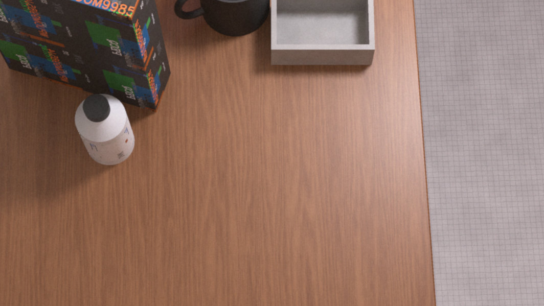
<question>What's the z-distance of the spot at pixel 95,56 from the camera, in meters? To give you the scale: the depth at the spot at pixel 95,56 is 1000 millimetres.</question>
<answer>1 meter</answer>
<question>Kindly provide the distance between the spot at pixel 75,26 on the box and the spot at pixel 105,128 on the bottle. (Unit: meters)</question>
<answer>Approximately 0.1 meters</answer>
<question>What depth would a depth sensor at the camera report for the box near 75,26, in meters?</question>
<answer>Approximately 0.95 meters</answer>
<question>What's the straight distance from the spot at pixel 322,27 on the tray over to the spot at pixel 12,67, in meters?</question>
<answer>Approximately 0.3 meters</answer>
